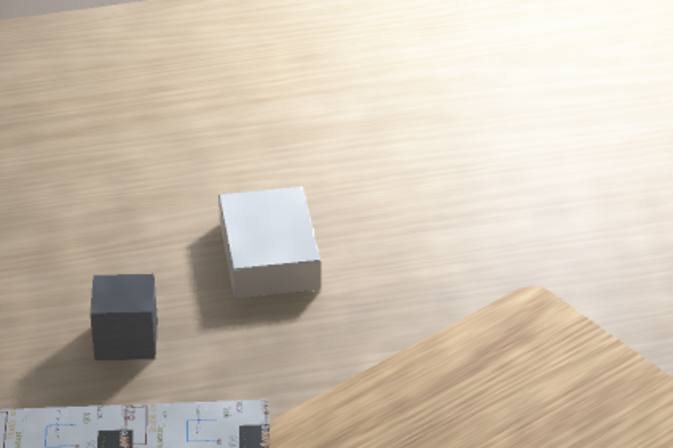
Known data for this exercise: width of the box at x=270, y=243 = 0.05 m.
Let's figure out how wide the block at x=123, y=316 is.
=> 0.03 m wide.
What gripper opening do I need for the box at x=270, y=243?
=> That's given as 0.05 m.
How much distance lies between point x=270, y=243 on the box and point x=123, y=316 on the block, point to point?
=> 0.11 m
